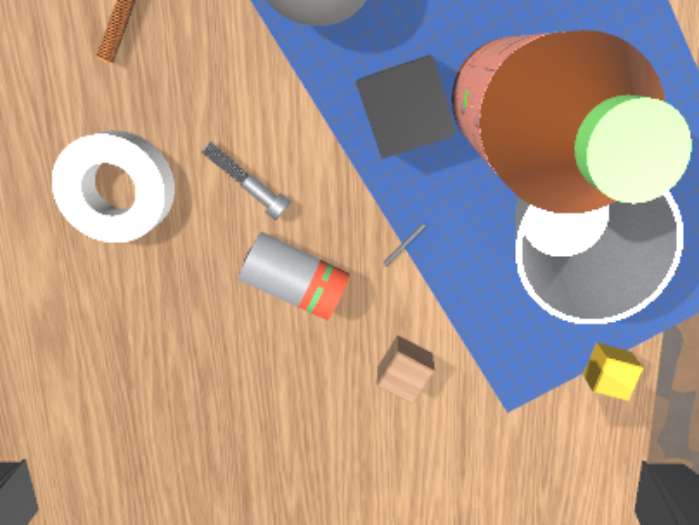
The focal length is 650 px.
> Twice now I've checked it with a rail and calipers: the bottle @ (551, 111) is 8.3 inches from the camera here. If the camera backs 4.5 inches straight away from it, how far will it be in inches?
12.8 inches.
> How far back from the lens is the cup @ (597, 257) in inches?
15.5 inches.
